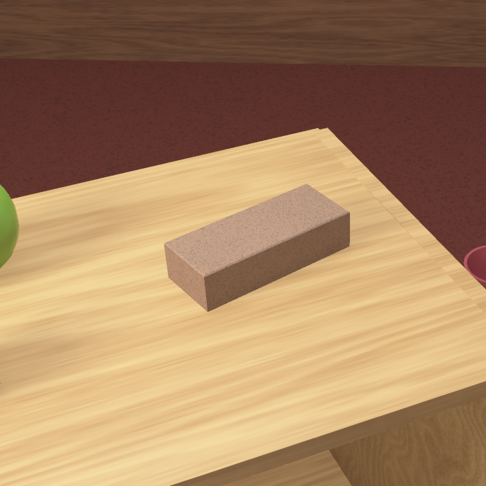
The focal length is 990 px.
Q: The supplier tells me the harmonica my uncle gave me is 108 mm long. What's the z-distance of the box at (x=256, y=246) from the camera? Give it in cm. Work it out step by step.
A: True size ≈ 10.9 cm
Endpoints: (174, 282), (346, 210)
Size in the image = sqrt((346 - 174)^2 + (282 - 210)^2) = 186 px
Depth = focal length * true size / size in the image = 990 * 10.9 / 186 = 58.0 cm
